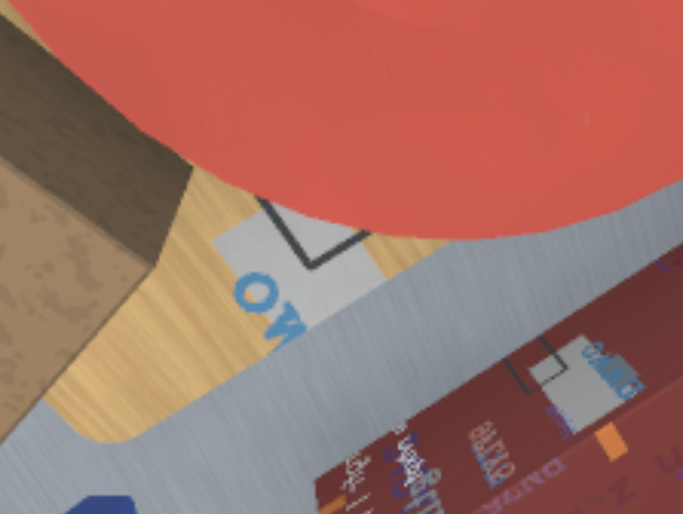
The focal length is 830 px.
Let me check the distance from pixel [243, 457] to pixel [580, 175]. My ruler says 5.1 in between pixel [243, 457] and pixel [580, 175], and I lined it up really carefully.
5.1 in
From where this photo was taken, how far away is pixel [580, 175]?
8.7 in
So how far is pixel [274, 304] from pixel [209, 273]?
0.7 in
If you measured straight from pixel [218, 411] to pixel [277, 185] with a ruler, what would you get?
3 in
